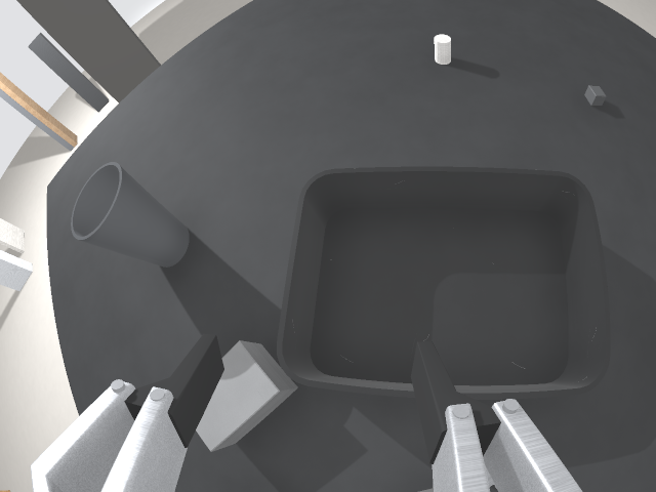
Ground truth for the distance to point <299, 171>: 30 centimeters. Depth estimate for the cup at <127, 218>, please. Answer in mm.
That's 220 millimeters.
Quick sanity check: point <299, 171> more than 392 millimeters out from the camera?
No
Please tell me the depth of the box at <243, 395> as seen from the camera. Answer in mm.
Depth: 200 millimeters.
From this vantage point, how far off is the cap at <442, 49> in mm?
287 millimeters.
